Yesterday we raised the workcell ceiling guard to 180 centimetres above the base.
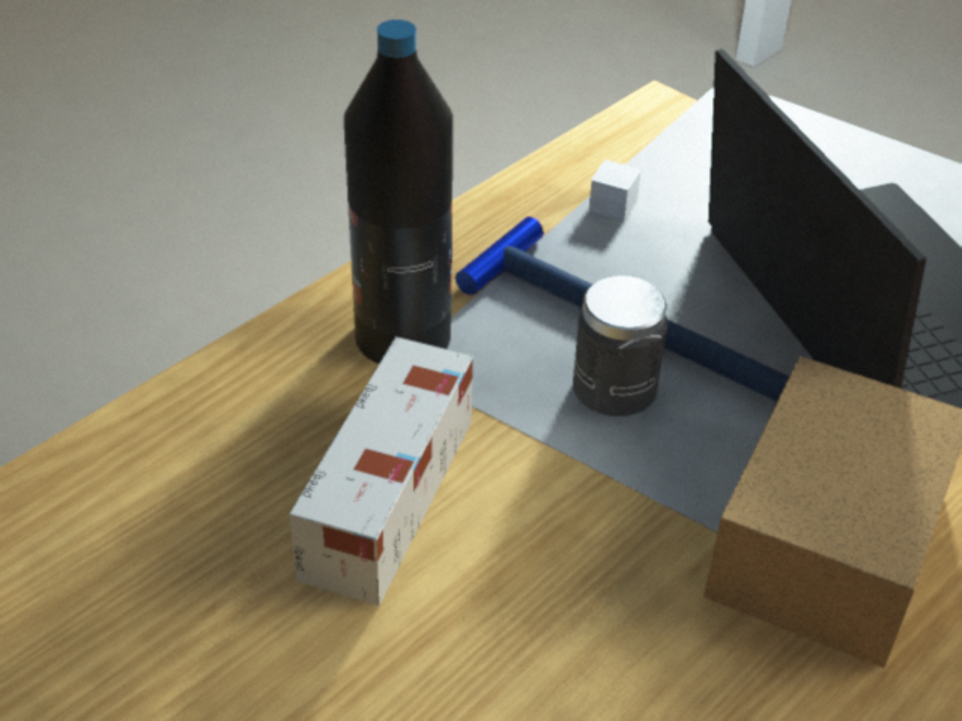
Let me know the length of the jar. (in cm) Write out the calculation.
Depth ≈ 113.8 cm
Edge pixels: (611, 415), (628, 278)
Size in the image = √((628 − 611)² + (415 − 278)²) = 138 px
Focal length ≈ 1340 px
Physical size = depth × size in the image ÷ focal length = 113.8 × 138 ÷ 1340 = 11.7 cm
